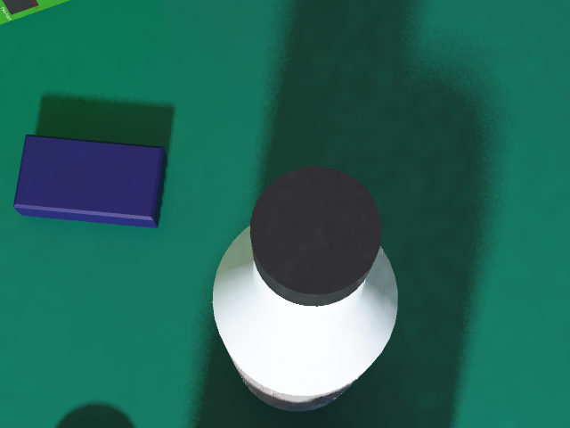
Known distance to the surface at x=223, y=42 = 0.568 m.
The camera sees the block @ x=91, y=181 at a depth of 0.523 m.
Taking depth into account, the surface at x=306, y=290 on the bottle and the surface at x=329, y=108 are 0.319 m apart.
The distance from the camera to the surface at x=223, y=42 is 0.568 m.
